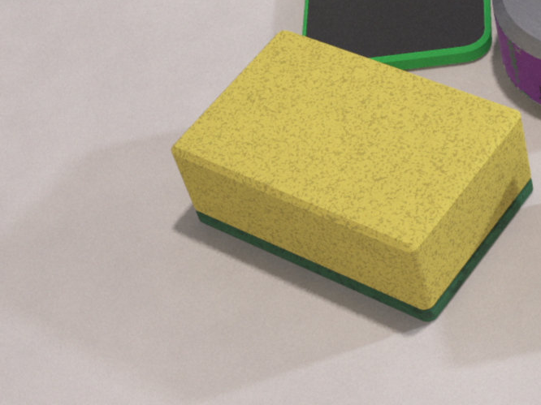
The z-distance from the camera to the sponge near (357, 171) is 53.3 cm.
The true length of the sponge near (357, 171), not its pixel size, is 11.3 cm.
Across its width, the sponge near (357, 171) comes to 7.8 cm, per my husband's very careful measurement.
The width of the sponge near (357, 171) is 7.8 cm.
